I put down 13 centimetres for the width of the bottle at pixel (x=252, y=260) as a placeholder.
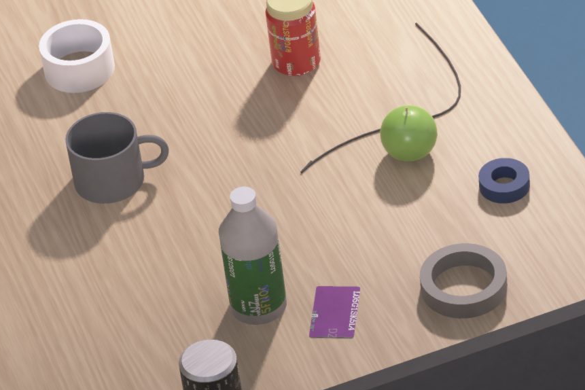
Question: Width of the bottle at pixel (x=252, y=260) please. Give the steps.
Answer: Depth ≈ 325.5 cm
Opposite edges: (223, 259), (279, 251)
Apparent size = √((279 - 223)² + (259 - 251)²) = 57 px
Focal length ≈ 2760 px
Real size = depth · apparent size / focal length = 325.5 · 57 / 2760 = 6.7 cm
